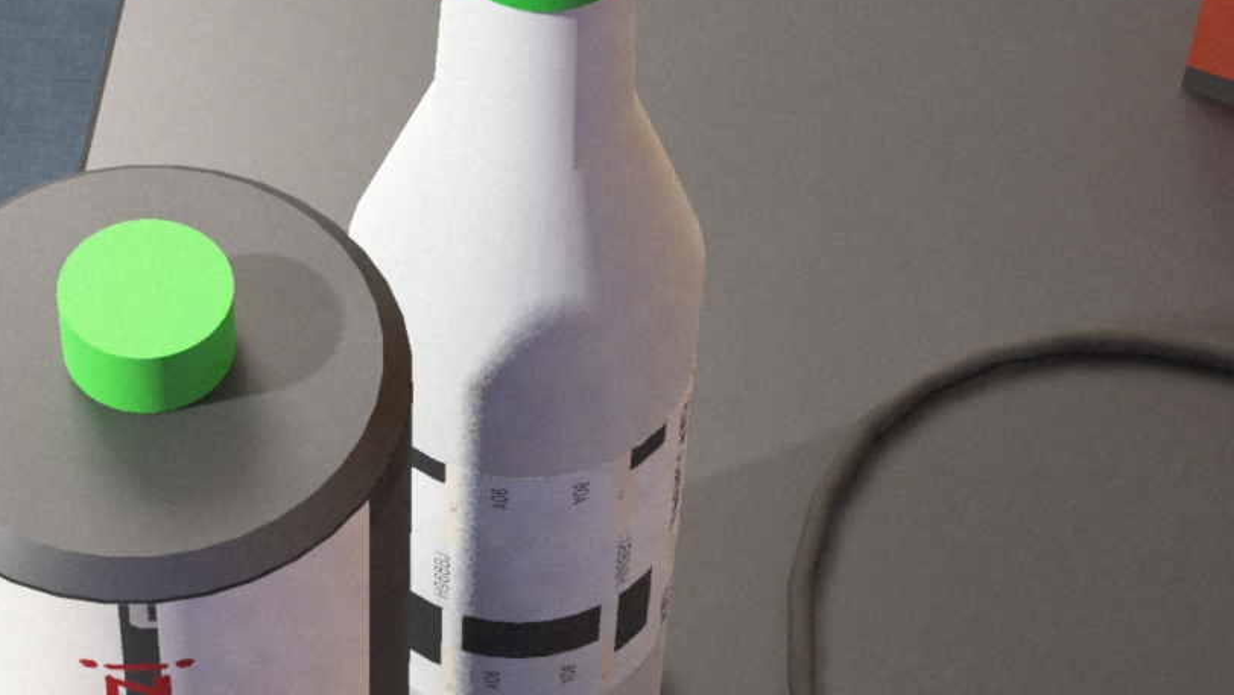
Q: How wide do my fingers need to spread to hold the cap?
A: approx. 0.9 inches
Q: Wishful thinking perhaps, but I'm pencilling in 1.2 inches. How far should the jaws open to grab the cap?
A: approx. 0.9 inches
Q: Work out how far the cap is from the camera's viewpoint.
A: approx. 19.3 inches
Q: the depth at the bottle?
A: approx. 23.2 inches
